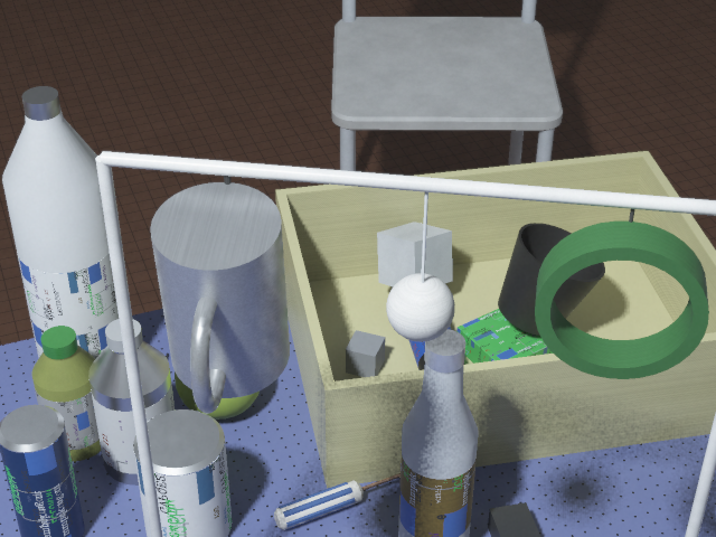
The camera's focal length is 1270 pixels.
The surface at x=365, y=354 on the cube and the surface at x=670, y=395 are 28.8 centimetres apart.
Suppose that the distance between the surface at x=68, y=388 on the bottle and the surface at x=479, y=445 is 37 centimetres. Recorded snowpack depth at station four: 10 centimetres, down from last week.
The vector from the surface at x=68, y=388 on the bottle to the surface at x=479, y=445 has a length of 37 centimetres.
